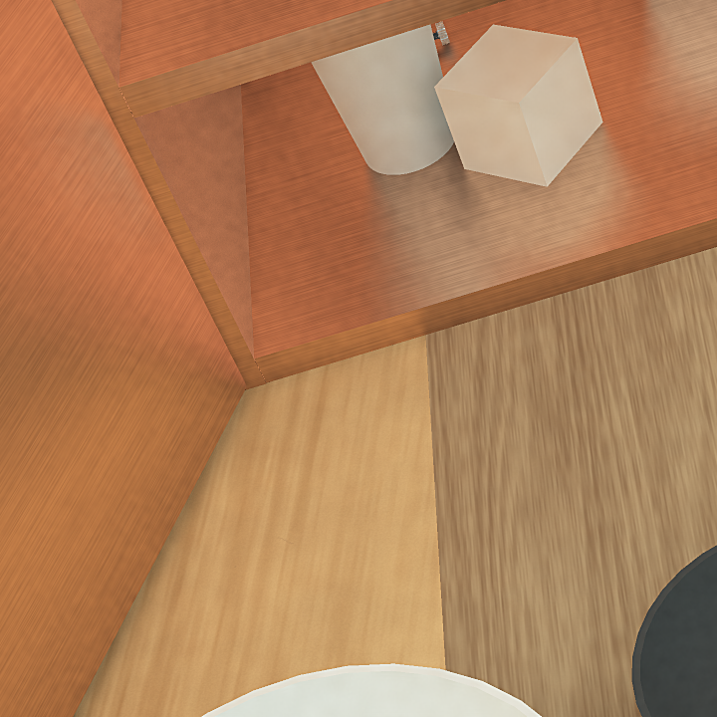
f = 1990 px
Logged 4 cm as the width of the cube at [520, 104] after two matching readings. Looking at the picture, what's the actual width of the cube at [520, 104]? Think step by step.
True size = 4.0 cm (your figure)
No estimate is needed, so the answer is 4.0 cm.
